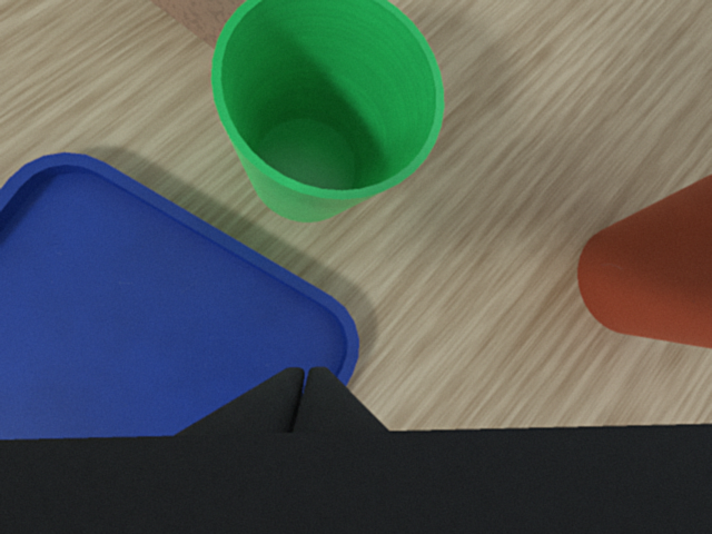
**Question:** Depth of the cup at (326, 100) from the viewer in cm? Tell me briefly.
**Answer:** Its depth is about 21.9 cm.

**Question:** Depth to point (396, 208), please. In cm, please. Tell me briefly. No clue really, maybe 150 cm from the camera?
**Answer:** Estimated at 24.1 cm.

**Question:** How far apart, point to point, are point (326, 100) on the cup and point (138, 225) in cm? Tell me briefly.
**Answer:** I get 10.2 cm.

